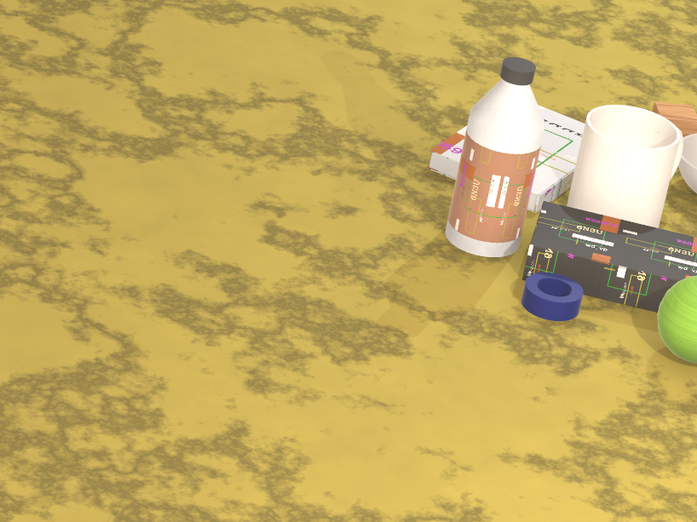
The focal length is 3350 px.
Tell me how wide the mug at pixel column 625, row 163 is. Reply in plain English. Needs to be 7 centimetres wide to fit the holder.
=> The mug at pixel column 625, row 163 measures 9 centimetres across.
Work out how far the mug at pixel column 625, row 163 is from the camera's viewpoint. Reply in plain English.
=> Along the camera's viewing axis, the mug at pixel column 625, row 163 is 304 centimetres out.
